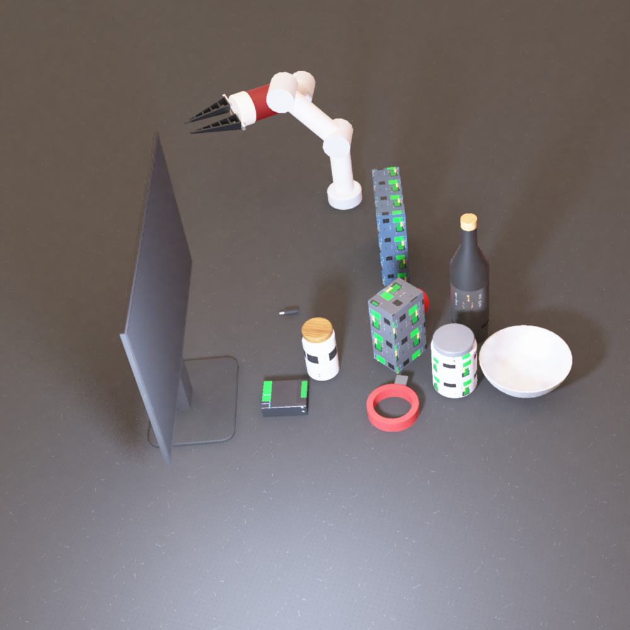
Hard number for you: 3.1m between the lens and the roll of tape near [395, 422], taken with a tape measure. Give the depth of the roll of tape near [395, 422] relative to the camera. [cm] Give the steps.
Depth = 310.0 cm (your figure)
Answer: 310.0 cm
